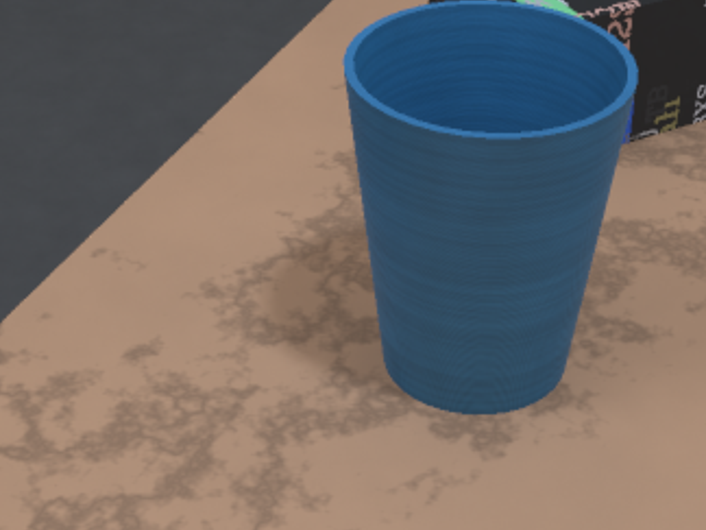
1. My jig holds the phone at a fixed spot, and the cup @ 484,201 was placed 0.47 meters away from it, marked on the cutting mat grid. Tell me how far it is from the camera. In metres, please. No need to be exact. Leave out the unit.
0.47
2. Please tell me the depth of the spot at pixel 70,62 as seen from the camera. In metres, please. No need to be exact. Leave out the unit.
2.37
